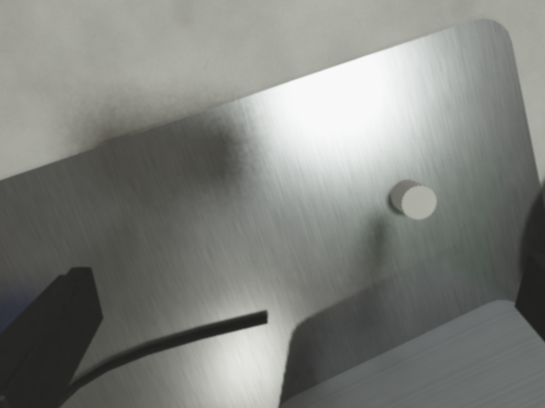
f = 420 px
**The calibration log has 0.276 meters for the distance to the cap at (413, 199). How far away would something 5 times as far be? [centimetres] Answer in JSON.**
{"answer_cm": 138}

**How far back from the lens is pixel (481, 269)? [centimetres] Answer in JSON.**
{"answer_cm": 31.4}

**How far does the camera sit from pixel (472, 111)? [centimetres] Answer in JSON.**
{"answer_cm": 29.1}

